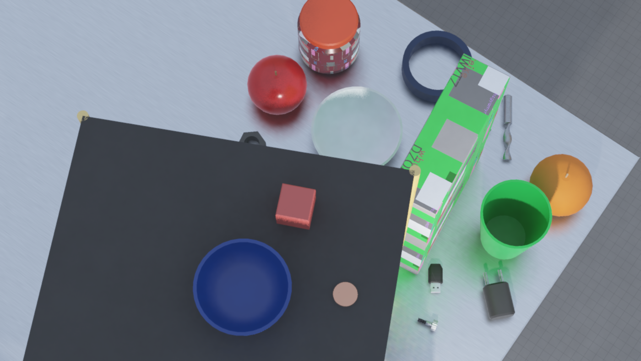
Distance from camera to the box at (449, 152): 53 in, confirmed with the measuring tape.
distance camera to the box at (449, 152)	53 in
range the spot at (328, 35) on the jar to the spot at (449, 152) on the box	12.8 in
